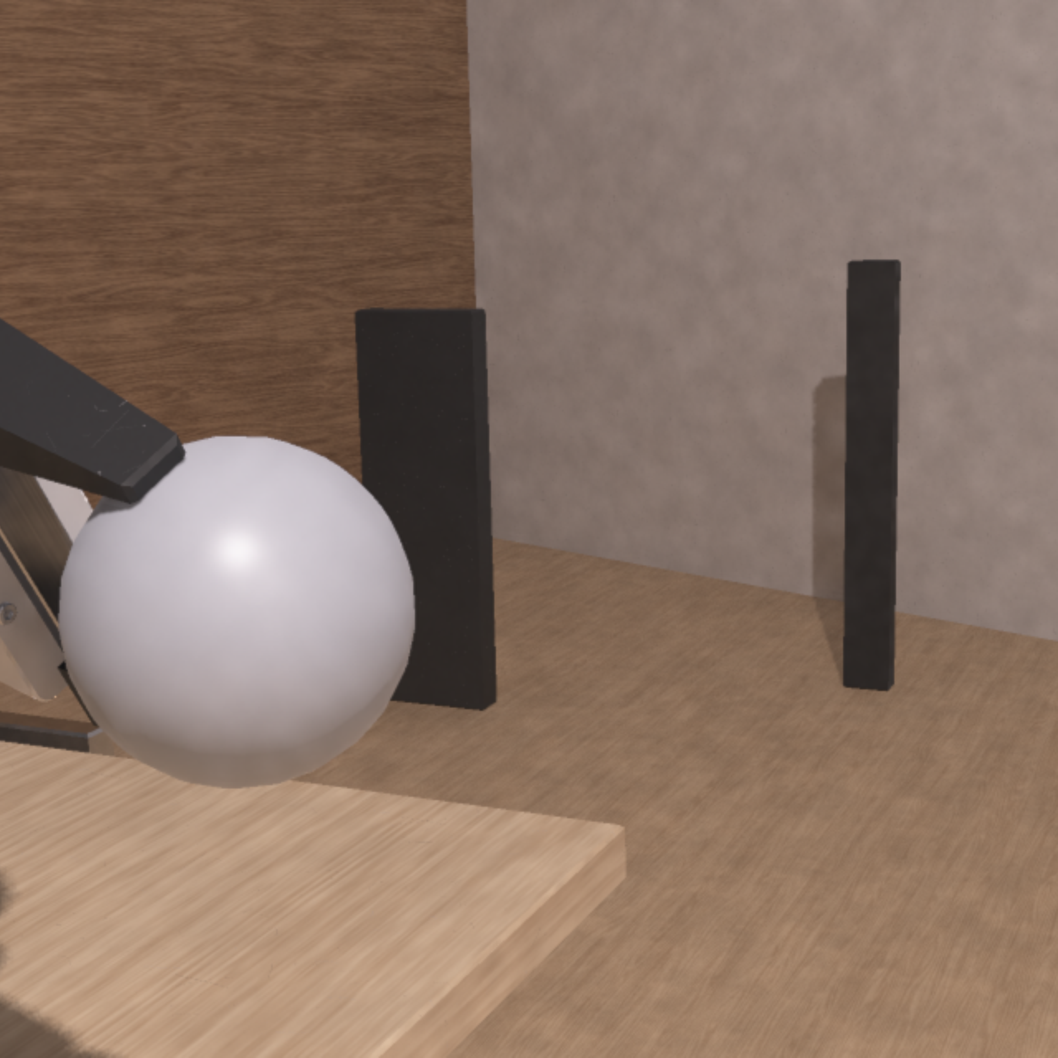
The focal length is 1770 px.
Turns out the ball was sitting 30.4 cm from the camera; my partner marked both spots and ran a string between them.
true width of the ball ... 6.4 cm
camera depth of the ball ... 30.4 cm
